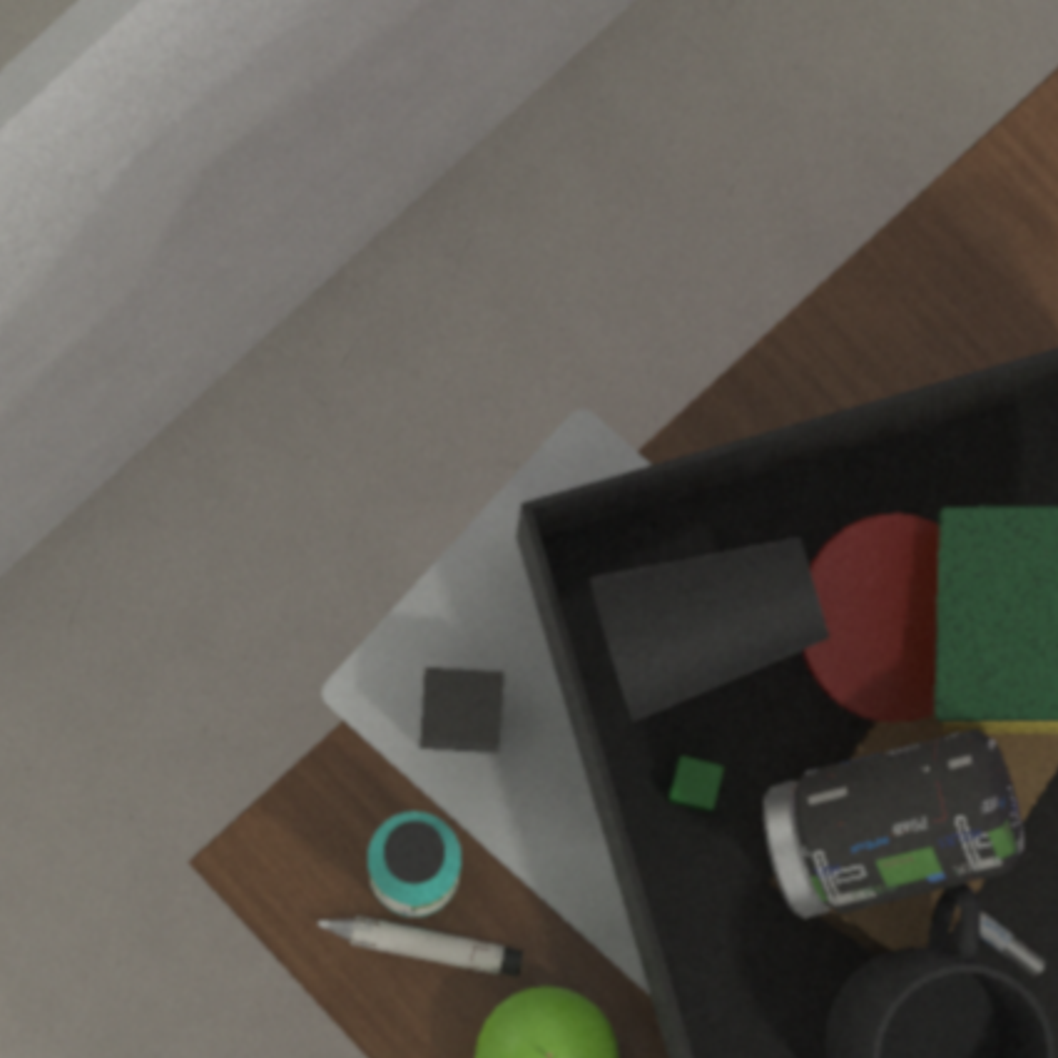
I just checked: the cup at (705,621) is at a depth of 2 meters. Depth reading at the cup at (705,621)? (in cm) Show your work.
Depth ≈ 200.0 cm (your figure)
There's nothing to calculate: the depth is 200.0 cm.
